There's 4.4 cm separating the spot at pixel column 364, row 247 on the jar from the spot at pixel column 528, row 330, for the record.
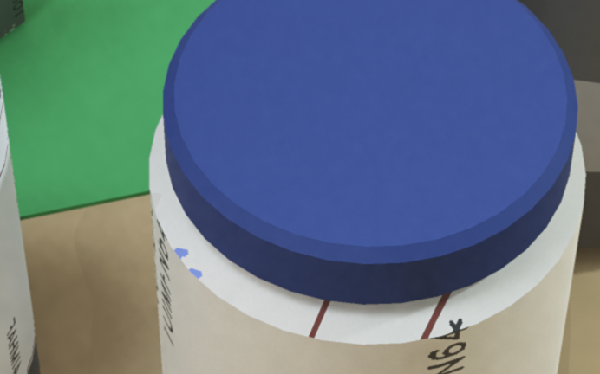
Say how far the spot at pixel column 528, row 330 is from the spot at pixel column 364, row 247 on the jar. 4.4 cm
